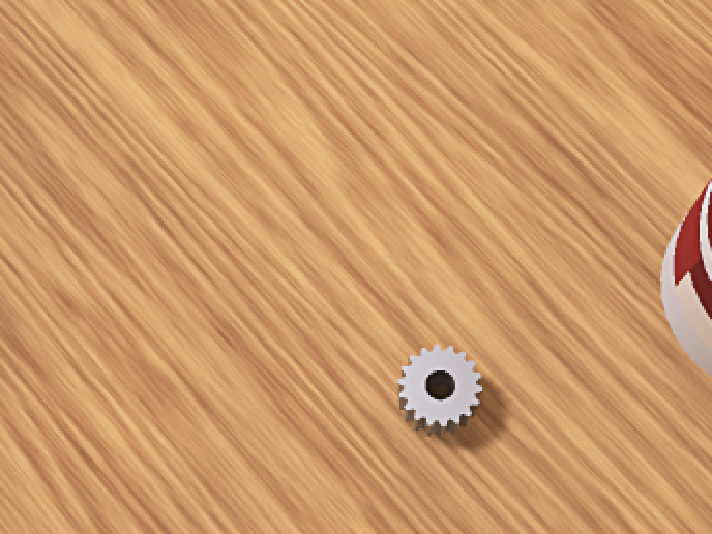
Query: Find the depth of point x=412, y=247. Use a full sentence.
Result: The camera is separated from point x=412, y=247 by 12.3 in.
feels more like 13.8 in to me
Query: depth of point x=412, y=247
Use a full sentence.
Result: The depth of point x=412, y=247 is 12.3 in.
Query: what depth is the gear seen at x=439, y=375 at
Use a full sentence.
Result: The depth of the gear seen at x=439, y=375 is 11.4 in.
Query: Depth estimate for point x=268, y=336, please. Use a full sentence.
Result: The z-distance from the camera to point x=268, y=336 is 12 in.
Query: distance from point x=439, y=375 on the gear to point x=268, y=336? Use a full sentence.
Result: A string stretched from point x=439, y=375 on the gear to point x=268, y=336 would measure 2 in.
